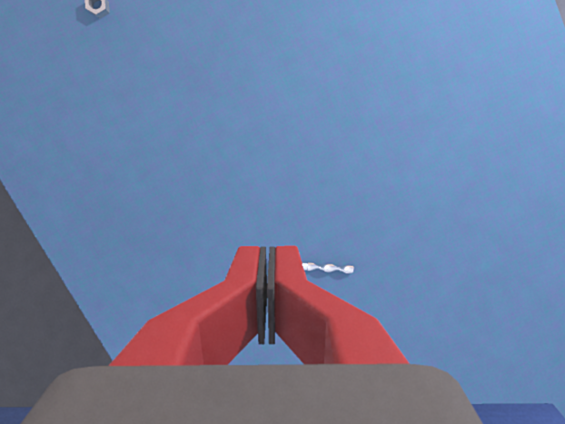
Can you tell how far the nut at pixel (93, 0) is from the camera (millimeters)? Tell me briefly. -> 282 mm.
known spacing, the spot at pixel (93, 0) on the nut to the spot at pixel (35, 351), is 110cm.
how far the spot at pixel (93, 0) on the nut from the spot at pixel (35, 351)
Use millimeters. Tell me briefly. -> Straight line: 1100 mm.
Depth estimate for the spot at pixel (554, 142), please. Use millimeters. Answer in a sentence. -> It's 329 mm away.
